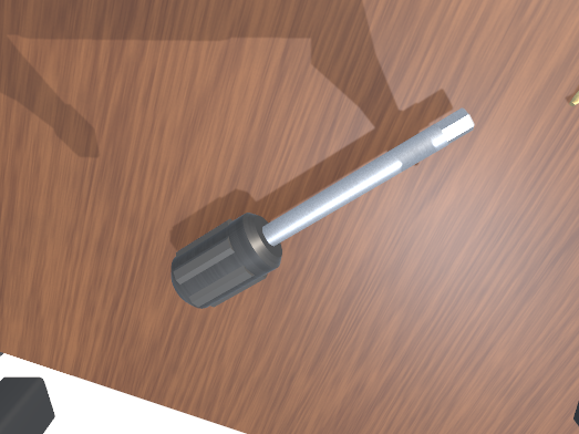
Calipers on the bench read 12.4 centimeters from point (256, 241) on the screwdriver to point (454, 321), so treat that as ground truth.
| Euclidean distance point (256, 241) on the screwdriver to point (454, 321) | 12.4 centimeters |
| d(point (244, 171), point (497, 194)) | 12.7 centimeters |
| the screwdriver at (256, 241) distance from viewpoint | 18.6 centimeters |
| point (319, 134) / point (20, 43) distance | 14.6 centimeters |
